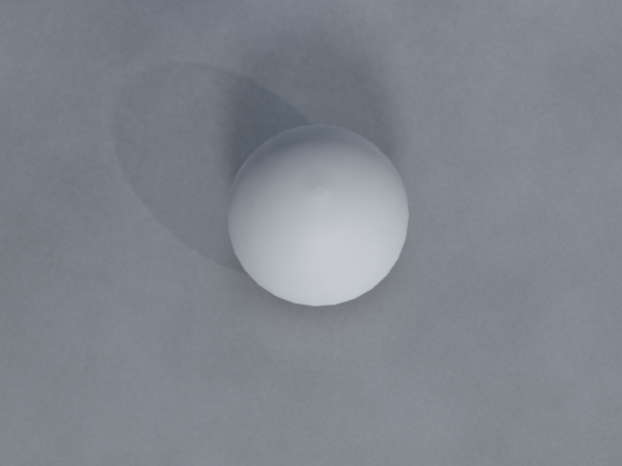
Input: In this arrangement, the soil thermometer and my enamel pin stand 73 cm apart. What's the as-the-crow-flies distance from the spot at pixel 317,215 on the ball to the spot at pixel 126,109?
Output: Roughly 7.4 cm in a straight line.
